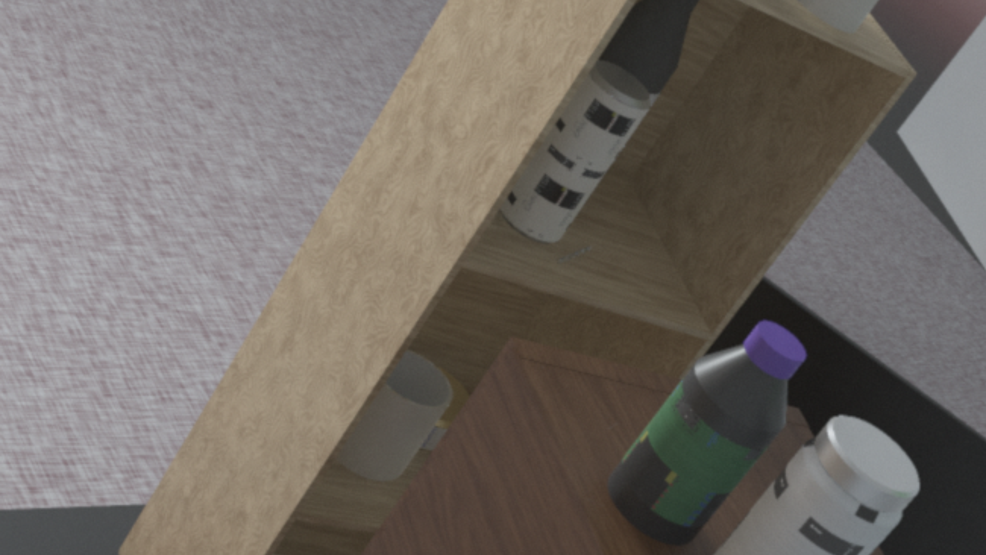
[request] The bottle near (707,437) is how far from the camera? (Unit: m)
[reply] 0.872
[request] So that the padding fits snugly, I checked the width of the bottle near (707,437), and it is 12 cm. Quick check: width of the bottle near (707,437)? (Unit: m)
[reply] 0.12
